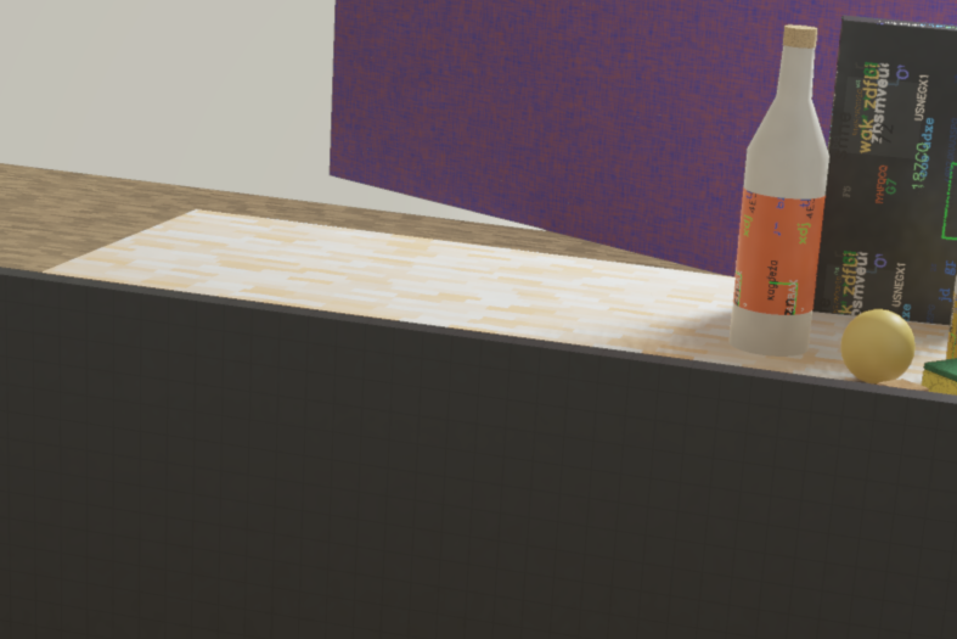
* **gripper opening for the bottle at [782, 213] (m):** 0.07
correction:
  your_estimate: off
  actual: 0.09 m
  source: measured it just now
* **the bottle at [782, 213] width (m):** 0.09
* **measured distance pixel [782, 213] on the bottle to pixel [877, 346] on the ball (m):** 0.2
